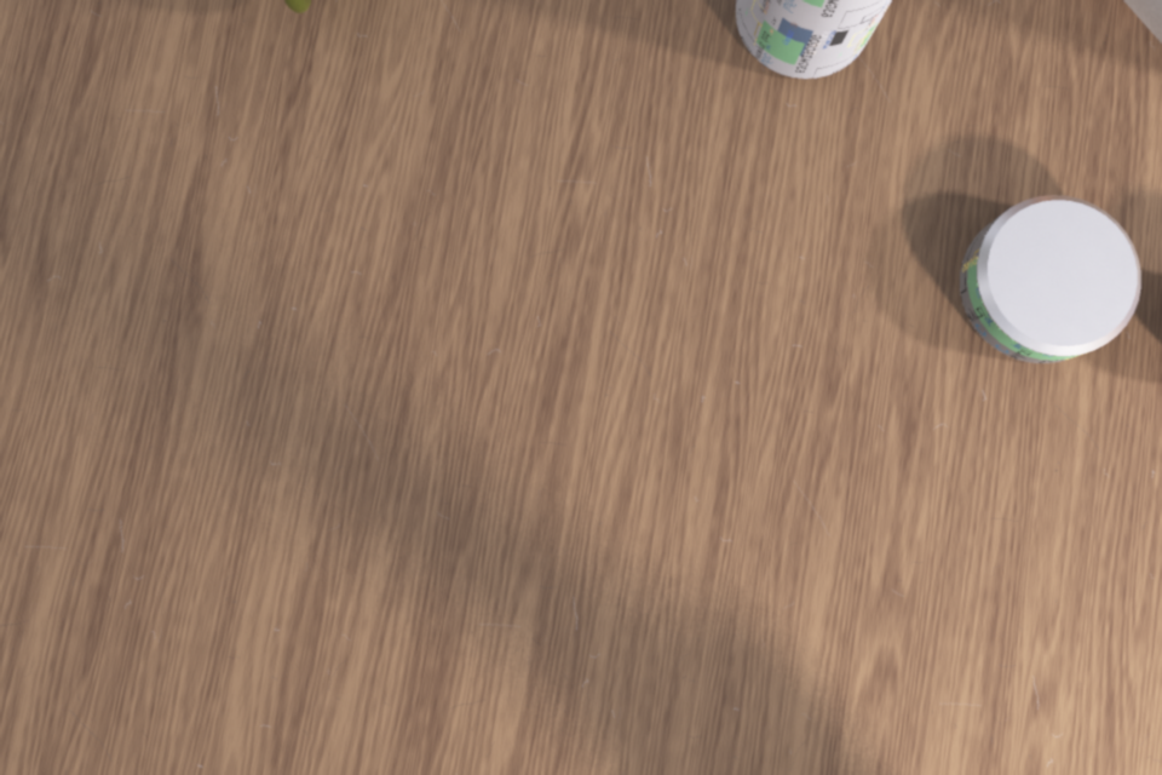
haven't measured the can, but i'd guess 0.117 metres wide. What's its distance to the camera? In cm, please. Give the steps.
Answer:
Actual size ≈ 8.9 cm
Edge pixels: (969, 320), (1129, 240)
Size in the image = √((1129 − 969)² + (320 − 240)²) = 179 px
Focal length ≈ 1120 px
Distance from the camera = focal length × actual size / size in the image = 1120 × 8.9 / 179 = 55.7 cm
